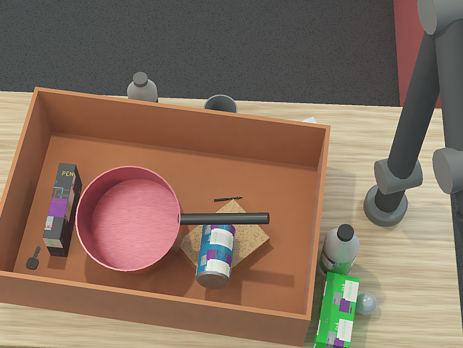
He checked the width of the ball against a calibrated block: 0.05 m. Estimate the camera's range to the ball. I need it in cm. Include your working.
True span ≈ 5.0 cm, as given
Edges: (356, 303), (376, 303)
Span in the image = 376 − 356 = 20 px
Focal length ≈ 850 px
Distance from the camera = focal length × true span / span in the image = 850 × 5.0 / 20 = 212.5 cm
